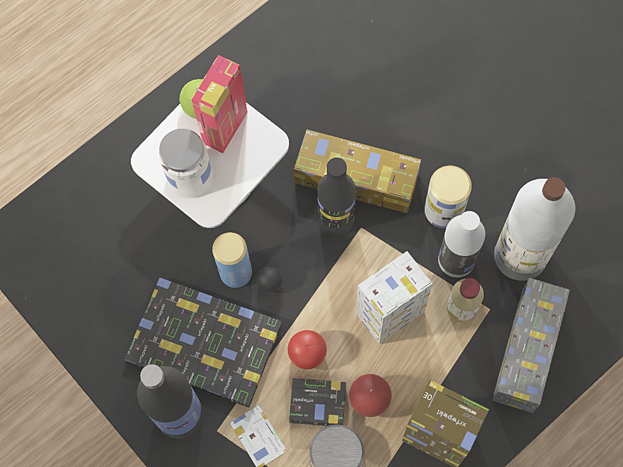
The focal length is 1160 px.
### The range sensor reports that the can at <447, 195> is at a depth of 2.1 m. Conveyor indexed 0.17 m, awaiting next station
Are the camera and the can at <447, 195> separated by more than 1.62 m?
Yes

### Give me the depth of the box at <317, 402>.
2.09 m

